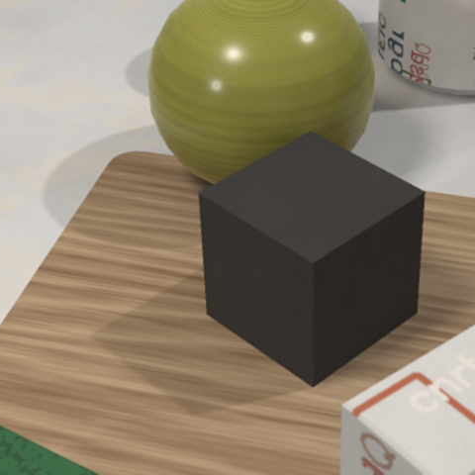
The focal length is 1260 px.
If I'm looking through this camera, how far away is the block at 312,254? 34.4cm.
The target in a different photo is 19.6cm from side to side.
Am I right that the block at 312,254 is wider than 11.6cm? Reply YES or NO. NO.
